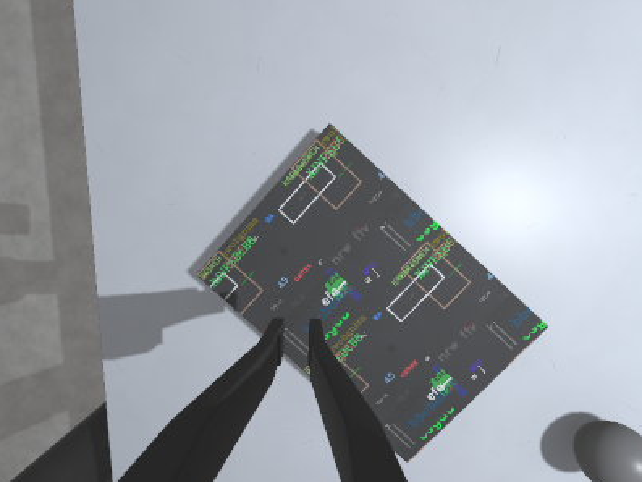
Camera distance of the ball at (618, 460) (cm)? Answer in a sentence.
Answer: That's 22.5cm.
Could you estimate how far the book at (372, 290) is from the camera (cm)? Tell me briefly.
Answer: Roughly 24.3cm from the viewpoint.
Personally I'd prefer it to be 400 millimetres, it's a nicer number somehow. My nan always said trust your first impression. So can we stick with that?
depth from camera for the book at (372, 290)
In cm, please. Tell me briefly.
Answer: Approximately 24.3cm.
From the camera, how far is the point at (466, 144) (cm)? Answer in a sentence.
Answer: The point at (466, 144) sits about 25.2cm away.
